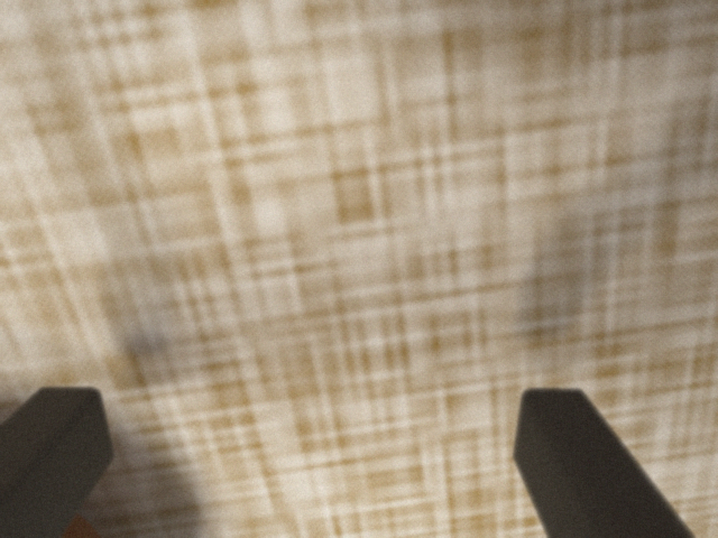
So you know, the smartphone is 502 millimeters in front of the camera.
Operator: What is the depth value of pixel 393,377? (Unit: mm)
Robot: About 97 millimetres.
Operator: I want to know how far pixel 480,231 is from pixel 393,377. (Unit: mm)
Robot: roughly 34 millimetres
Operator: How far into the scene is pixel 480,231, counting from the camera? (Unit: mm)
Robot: The camera is 87 millimetres from pixel 480,231.
